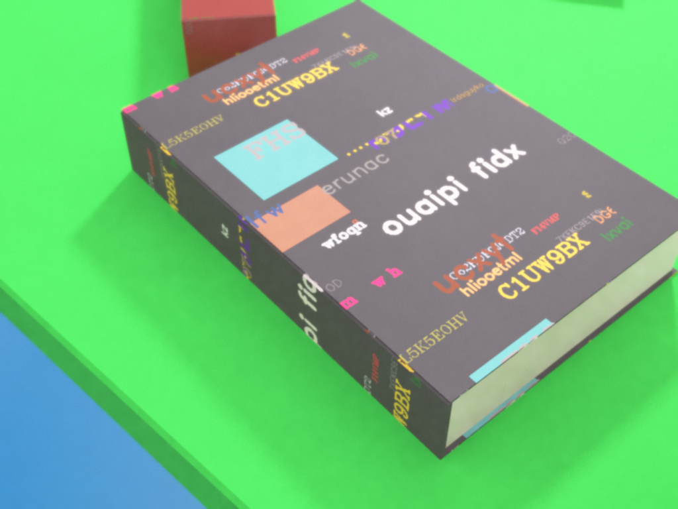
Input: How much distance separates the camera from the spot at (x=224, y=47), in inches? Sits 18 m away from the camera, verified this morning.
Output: 18 m can't be right. It looks like about 18.5 inches.
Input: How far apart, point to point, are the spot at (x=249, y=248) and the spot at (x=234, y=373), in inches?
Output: 2 inches
